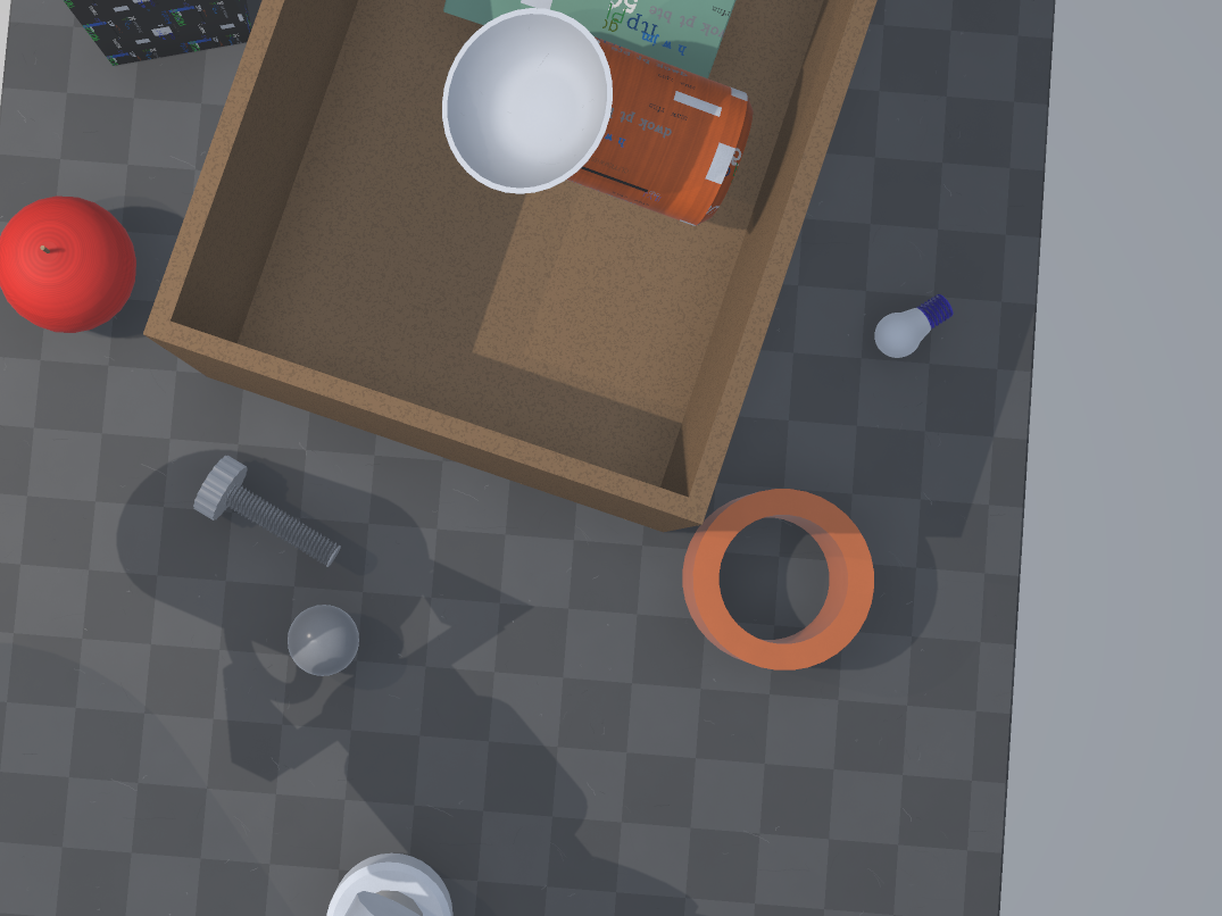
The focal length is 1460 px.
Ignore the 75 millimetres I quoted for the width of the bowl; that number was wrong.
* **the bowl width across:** 95 millimetres
